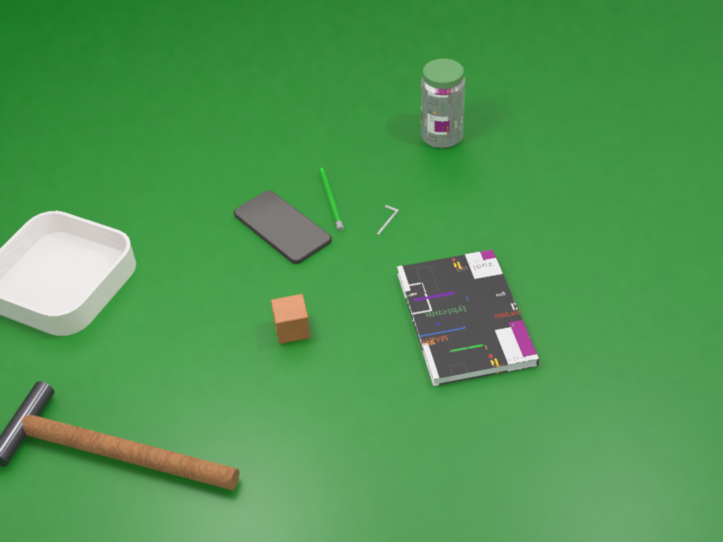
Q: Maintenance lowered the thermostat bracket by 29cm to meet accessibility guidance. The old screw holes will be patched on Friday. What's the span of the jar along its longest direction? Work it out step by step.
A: Depth ~ 152.6 cm
Endpoints: (443, 59), (443, 147)
Size in the image = 147 - 59 = 88 px
Focal length ~ 1000 px
True size = depth * size in the image / focal length = 152.6 * 88 / 1000 = 13.4 cm
